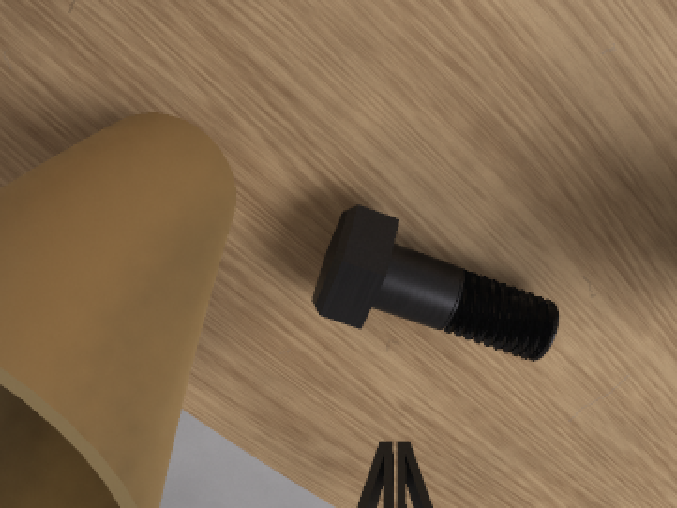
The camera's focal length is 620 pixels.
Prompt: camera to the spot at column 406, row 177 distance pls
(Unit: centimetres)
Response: 17.6 centimetres

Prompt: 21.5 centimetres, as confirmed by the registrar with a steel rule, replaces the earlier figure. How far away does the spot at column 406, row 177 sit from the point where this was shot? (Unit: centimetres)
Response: 21.5 centimetres

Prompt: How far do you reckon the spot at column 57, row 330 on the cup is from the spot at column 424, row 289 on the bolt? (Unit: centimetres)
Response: 12.9 centimetres

